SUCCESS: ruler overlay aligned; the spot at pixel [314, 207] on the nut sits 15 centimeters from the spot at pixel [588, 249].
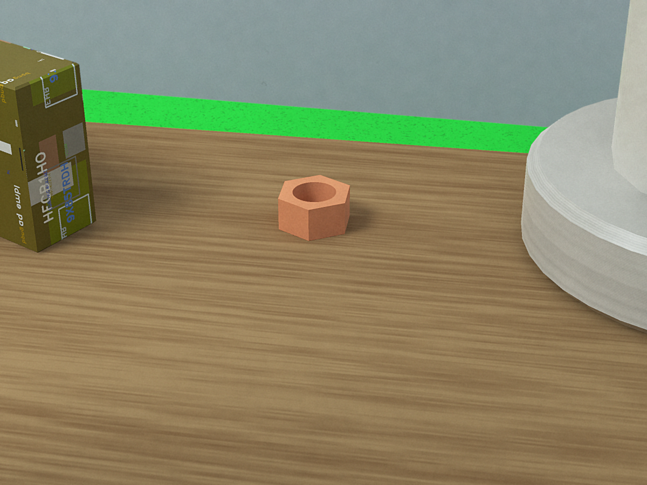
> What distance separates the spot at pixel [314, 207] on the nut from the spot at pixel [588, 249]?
15 centimeters
